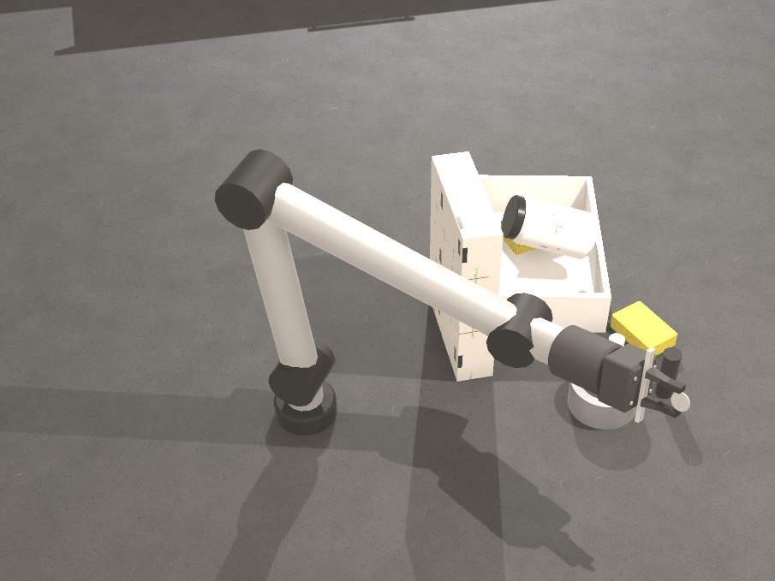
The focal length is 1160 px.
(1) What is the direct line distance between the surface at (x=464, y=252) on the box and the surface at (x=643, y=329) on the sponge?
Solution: 0.37 m
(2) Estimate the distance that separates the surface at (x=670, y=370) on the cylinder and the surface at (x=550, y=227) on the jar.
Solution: 0.3 m
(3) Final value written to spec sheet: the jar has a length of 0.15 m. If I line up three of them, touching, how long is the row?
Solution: 0.45 m
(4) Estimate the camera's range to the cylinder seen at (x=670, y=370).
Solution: 1.7 m
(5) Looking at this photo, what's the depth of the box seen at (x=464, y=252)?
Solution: 1.57 m
